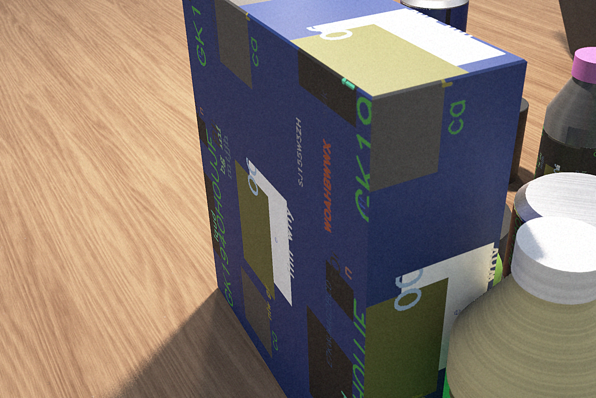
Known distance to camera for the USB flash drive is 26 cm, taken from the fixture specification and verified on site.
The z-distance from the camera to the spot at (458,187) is 23 cm.
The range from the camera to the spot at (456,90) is 21 cm.
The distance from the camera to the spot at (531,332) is 22 cm.
